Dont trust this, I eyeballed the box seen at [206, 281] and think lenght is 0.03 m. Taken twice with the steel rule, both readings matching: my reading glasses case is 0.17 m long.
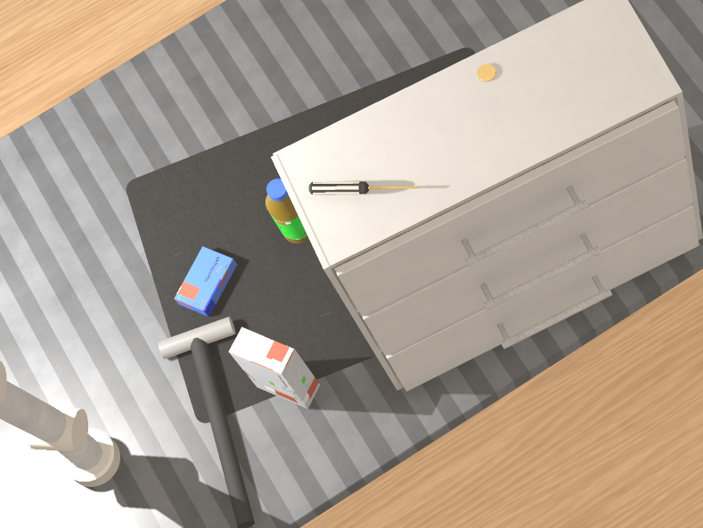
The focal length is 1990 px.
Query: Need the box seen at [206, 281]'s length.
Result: 0.09 m
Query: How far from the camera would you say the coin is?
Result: 2.49 m
